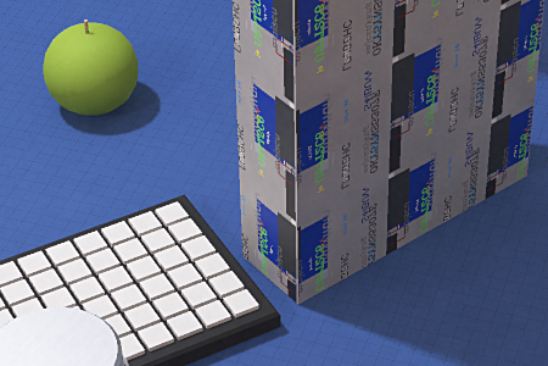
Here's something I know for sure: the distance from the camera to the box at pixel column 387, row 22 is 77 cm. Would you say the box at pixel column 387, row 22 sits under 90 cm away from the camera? yes
